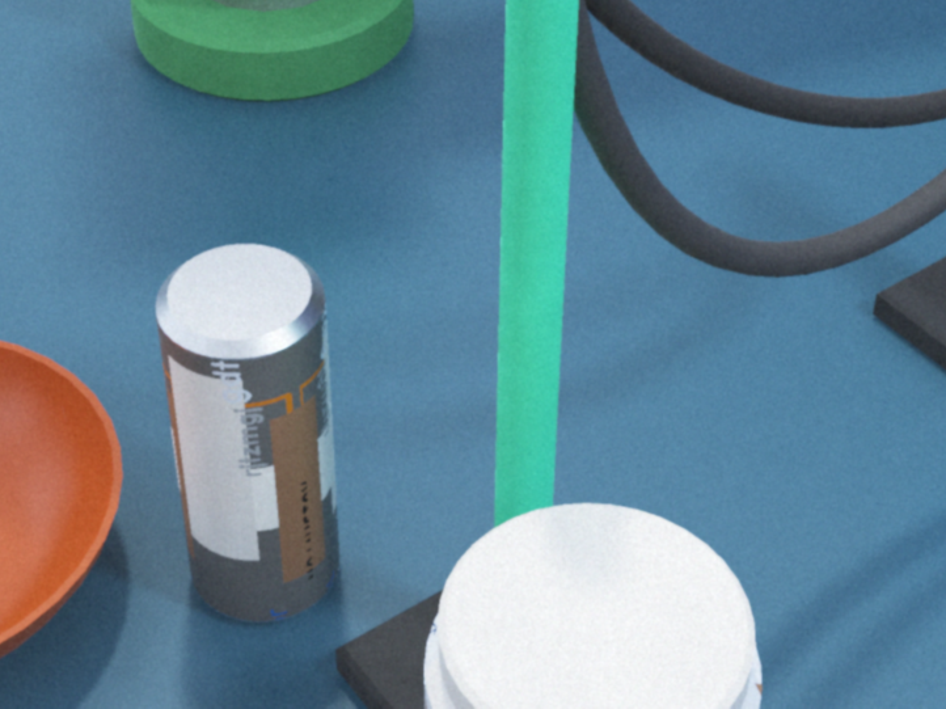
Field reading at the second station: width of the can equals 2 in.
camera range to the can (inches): 22.8
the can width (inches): 2
